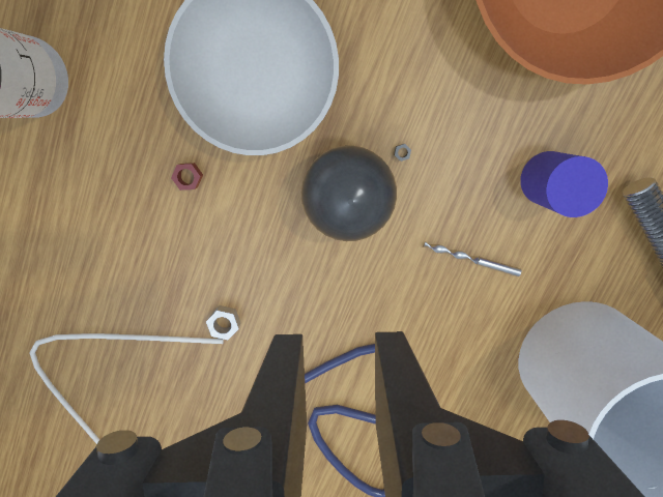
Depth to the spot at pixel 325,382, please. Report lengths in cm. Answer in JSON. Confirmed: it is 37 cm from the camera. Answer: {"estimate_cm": 37}
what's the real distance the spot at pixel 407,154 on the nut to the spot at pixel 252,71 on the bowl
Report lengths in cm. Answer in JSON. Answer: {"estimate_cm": 10.8}
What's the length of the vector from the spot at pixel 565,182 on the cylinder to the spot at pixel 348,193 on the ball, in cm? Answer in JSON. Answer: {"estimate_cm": 12.4}
